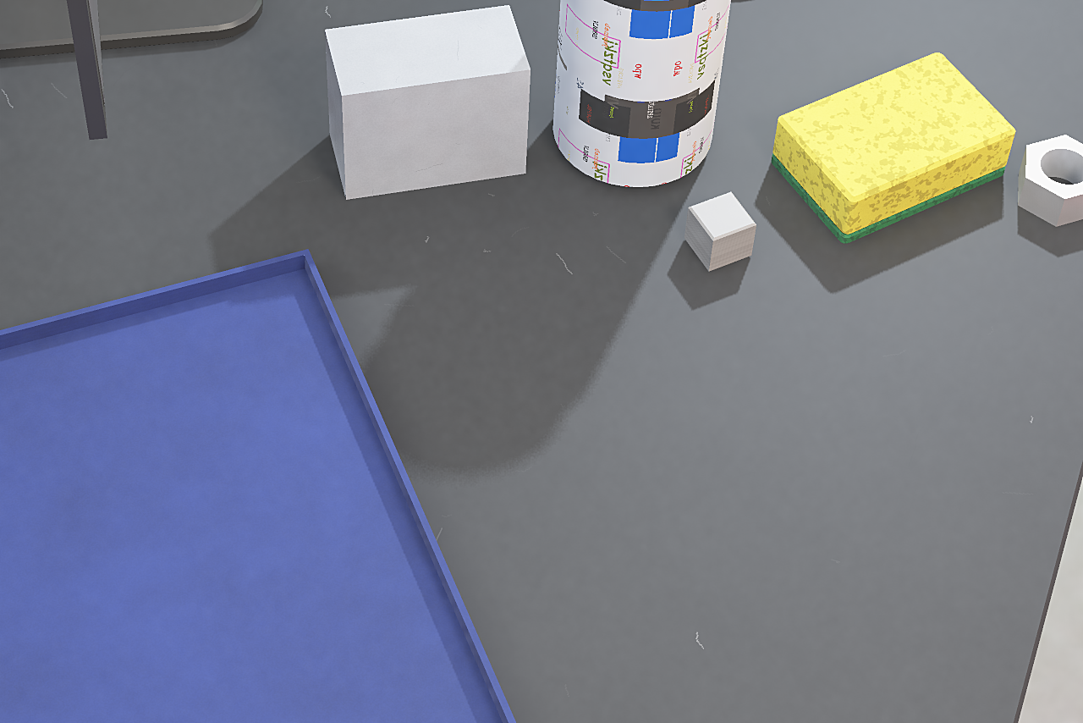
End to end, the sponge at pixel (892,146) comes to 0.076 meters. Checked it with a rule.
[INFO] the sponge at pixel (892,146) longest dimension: 0.076 meters
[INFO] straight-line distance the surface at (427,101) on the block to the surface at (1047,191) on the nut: 0.219 meters
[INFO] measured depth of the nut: 0.81 meters
